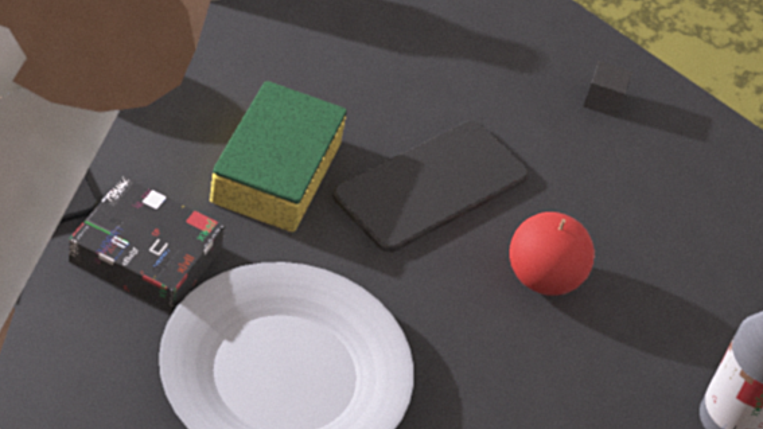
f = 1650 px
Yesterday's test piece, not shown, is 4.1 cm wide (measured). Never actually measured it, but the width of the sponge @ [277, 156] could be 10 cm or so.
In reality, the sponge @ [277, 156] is 8 cm wide.
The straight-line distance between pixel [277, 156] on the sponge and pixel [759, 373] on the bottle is 39 cm.
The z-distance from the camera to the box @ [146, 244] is 121 cm.
